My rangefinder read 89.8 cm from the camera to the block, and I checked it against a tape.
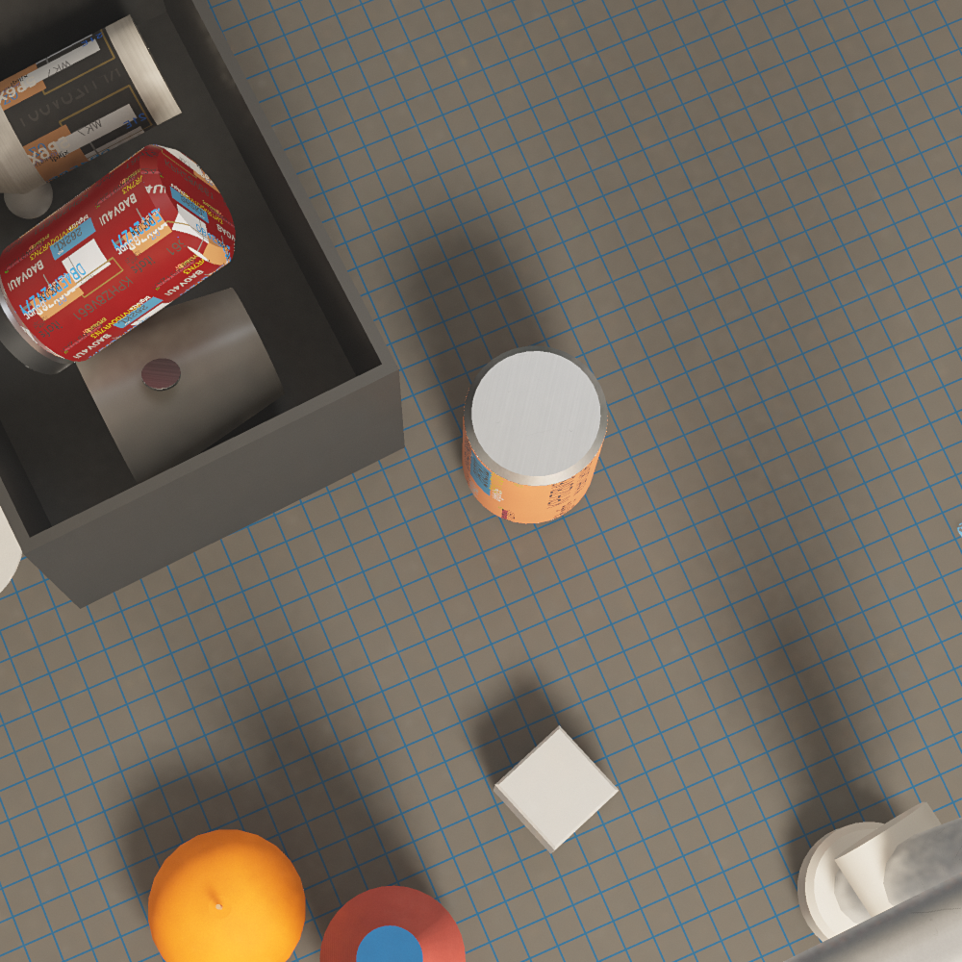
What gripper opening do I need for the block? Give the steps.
Distance ~ 89.8 cm (from the question)
Edges: (520, 821), (588, 758)
Size in the image = sqrt((588 - 520)**2 + (821 - 758)**2) = 93 px
Focal length ~ 2250 px
Actual size = distance * size in the image / focal length = 89.8 * 93 / 2250 = 3.7 cm
